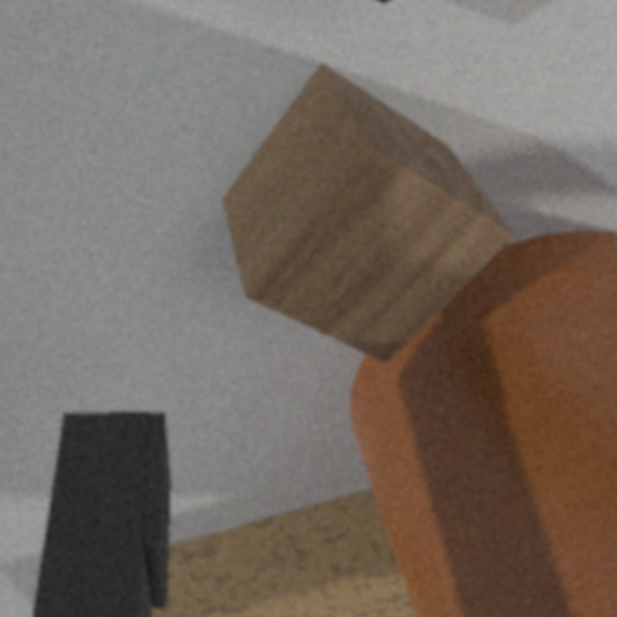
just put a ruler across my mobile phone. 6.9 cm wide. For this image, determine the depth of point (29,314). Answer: Depth: 15.8 cm.
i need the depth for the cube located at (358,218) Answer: That's 12.3 cm.
